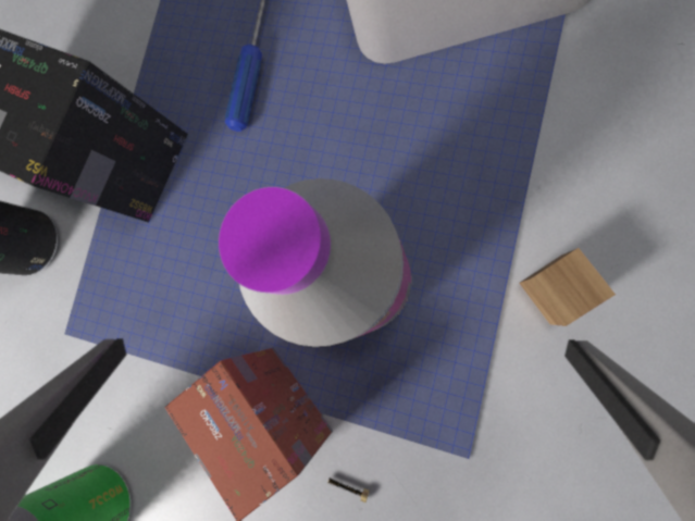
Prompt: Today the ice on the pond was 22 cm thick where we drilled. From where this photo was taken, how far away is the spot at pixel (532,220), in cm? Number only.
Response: 27.8

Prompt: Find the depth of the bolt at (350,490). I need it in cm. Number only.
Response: 27.5

